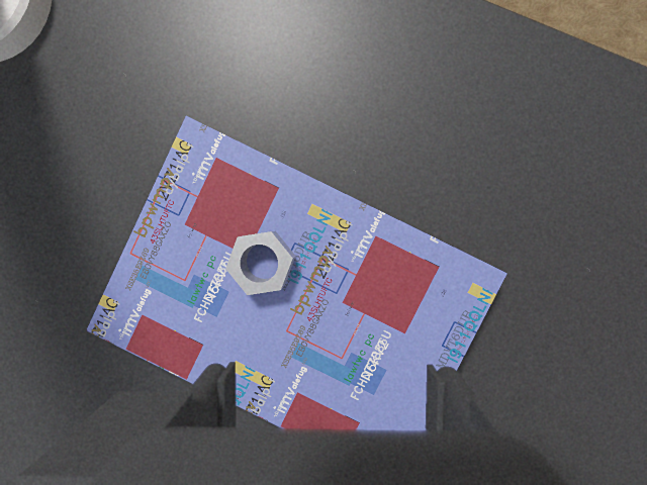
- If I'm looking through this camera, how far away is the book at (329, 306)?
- Approx. 9.9 in.
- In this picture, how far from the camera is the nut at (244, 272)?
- Approx. 9.4 in.
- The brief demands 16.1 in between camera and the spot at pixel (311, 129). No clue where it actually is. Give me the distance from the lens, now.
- Approx. 10.6 in.
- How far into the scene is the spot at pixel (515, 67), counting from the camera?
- Approx. 10.4 in.
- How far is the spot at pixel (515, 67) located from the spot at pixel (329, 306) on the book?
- Approx. 7.2 in.
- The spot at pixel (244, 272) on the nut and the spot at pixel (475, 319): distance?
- Approx. 5.3 in.
